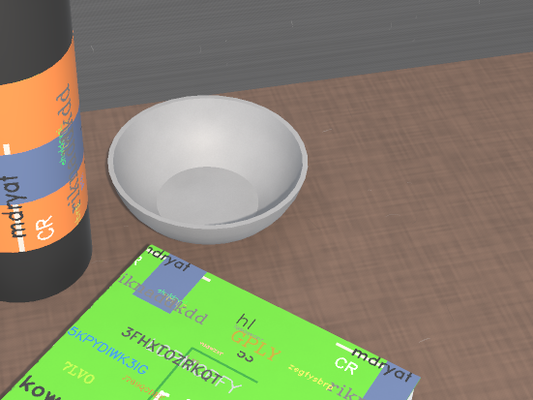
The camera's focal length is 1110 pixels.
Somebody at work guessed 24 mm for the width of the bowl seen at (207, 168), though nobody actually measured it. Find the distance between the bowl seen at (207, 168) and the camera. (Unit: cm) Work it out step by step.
Real size ≈ 11.2 cm
Edge pixels: (108, 163), (305, 175)
Size in pixels = √((305 - 108)² + (175 - 163)²) = 197 px
Depth = focal length × real size / size in pixels = 1110 × 11.2 / 197 = 63.1 cm
